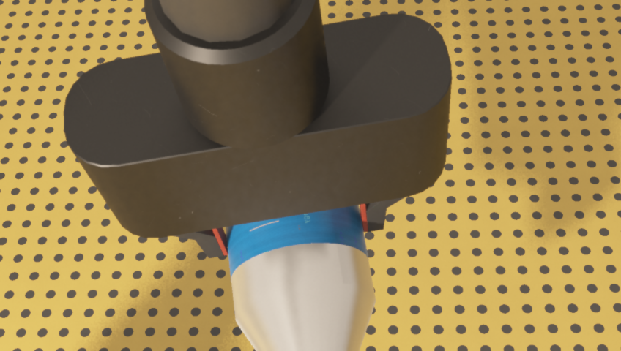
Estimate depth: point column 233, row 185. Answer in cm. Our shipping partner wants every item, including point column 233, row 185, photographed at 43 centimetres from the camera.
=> It's 34.7 centimetres away.
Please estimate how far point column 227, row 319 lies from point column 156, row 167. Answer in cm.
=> 25.8 centimetres or so.
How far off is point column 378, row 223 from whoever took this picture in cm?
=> Approximately 43.7 centimetres.
